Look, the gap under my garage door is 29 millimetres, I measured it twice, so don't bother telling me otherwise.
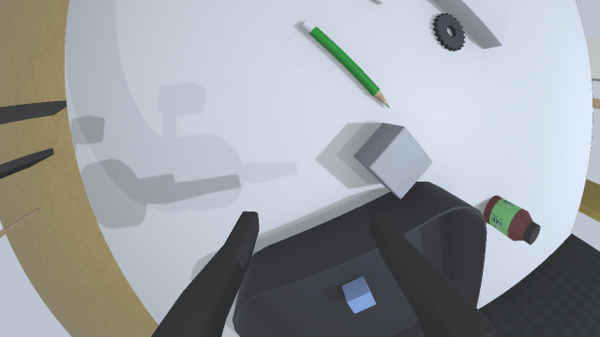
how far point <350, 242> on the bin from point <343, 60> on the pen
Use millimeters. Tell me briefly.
Roughly 170 millimetres.
